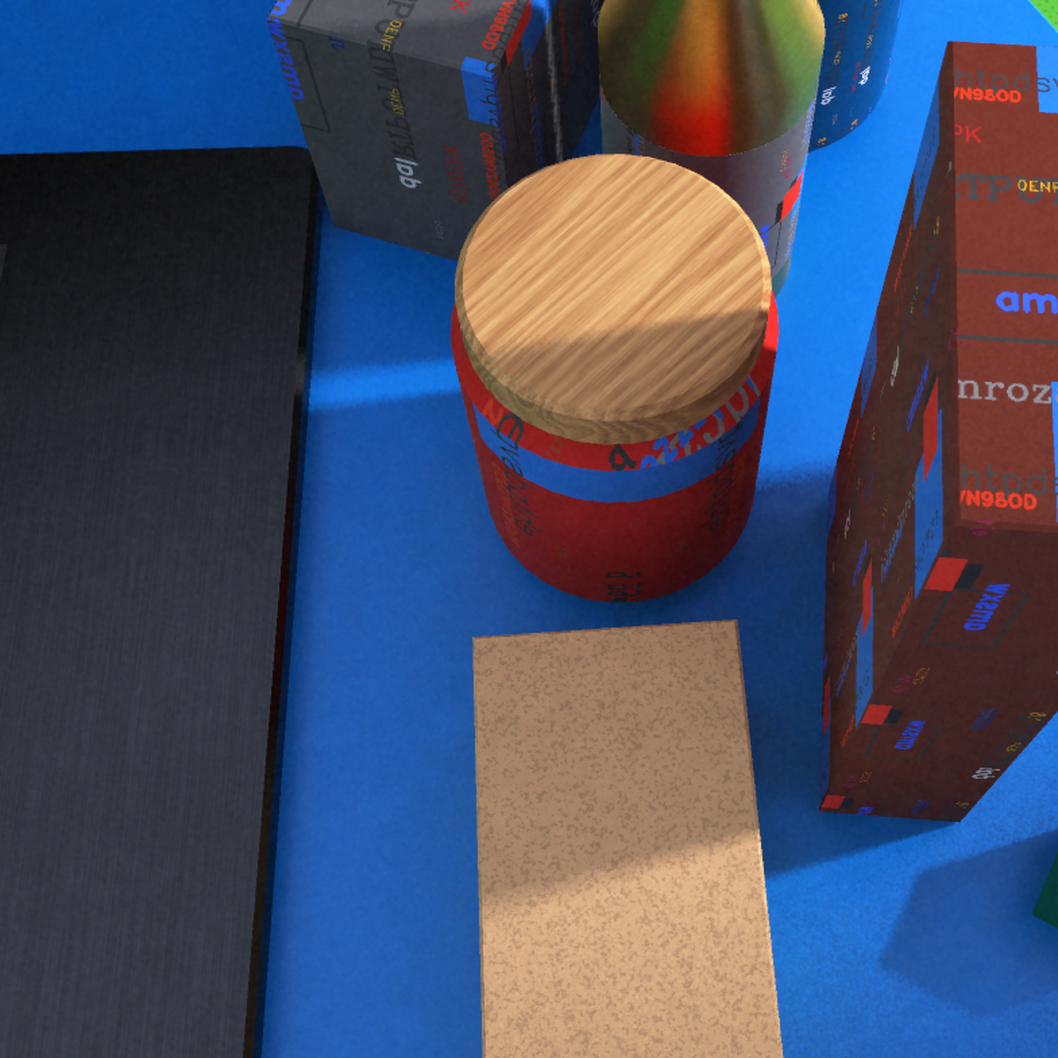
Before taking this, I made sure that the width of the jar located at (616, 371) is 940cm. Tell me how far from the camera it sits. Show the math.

940cm can't be right, so I'll go by the picture.
Physical size ~ 7.3 cm
Edge pixels: (459, 378), (771, 378)
Size in pixels = 771 - 459 = 312 px
Focal length ~ 1440 px
Distance from the camera = focal length * physical size / size in pixels = 1440 * 7.3 / 312 = 33.7 cm
